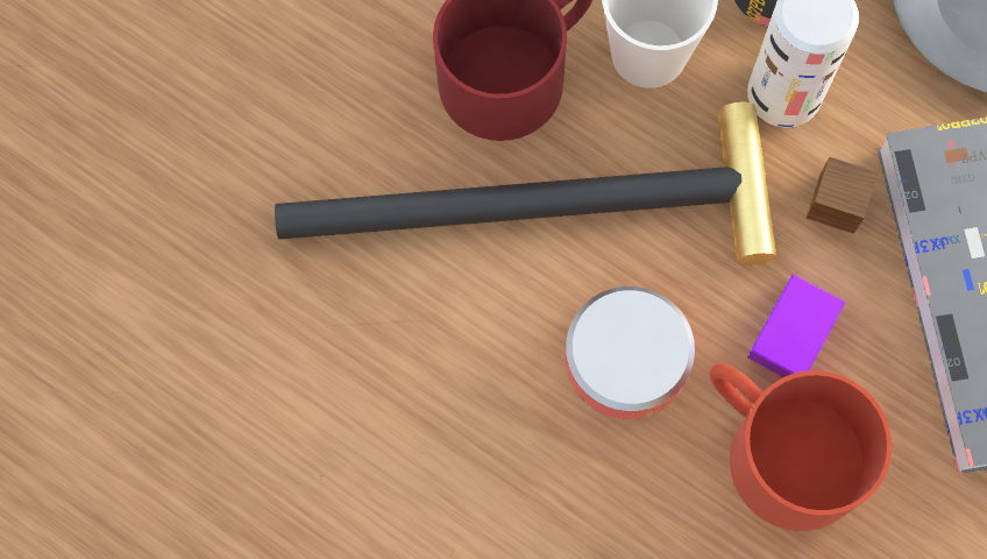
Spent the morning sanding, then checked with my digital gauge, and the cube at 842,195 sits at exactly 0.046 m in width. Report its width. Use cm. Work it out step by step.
True size = 4.6 cm (your figure)
There's nothing to calculate: the width is 4.6 cm.
